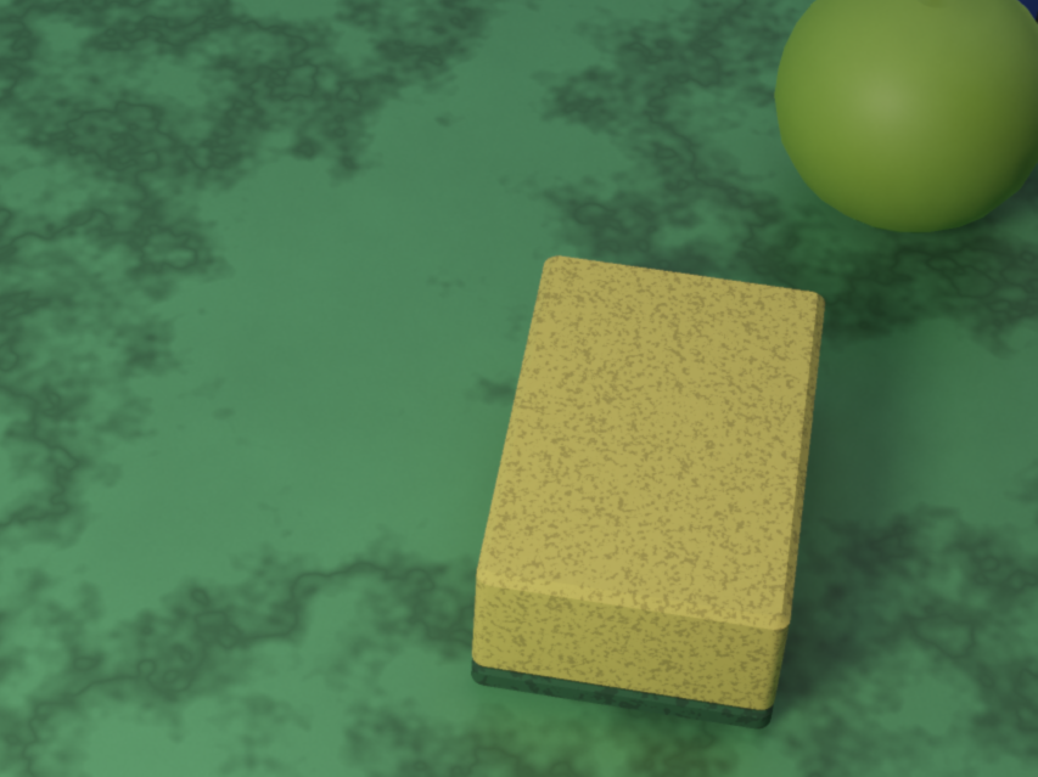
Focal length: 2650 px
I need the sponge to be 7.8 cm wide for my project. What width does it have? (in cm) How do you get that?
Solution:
Distance from the camera ~ 57.8 cm
Edges: (499, 469), (801, 512)
Apparent span = sqrt((801 - 499)**2 + (512 - 469)**2) = 305 px
Real span = distance from the camera * apparent span / focal length = 57.8 * 305 / 2650 = 6.7 cm
